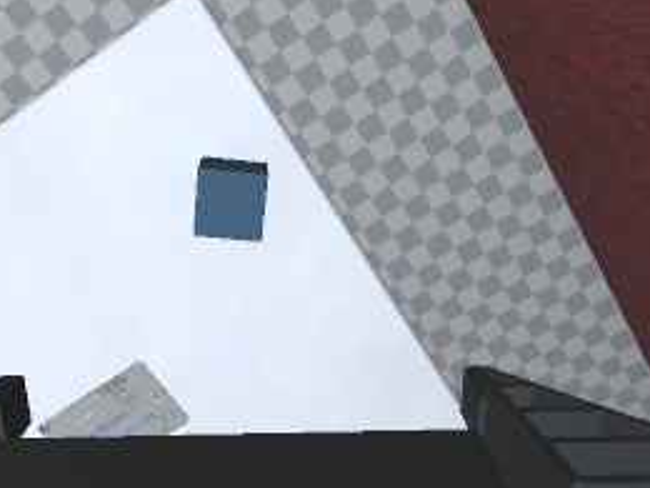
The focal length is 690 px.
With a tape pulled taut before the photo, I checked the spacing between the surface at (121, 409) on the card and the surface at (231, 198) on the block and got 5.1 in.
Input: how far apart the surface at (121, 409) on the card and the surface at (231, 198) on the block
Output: 5.1 in
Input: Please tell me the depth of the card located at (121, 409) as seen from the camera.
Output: ~13 in
